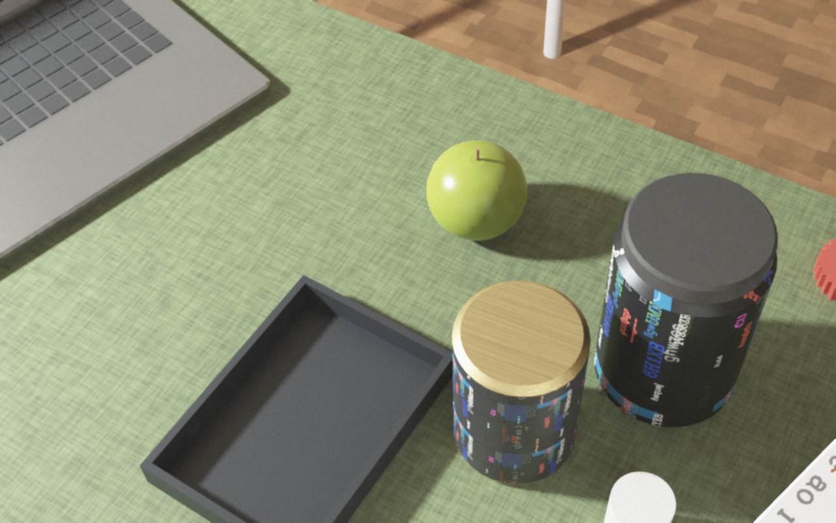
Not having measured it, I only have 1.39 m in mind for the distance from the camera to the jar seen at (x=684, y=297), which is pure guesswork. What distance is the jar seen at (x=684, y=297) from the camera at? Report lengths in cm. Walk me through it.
Real span ≈ 8.5 cm
Opposite edges: (606, 286), (761, 313)
Span in the image = √((761 − 606)² + (313 − 286)²) = 157 px
Focal length ≈ 1150 px
Distance = focal length × real span / span in the image = 1150 × 8.5 / 157 = 62.3 cm
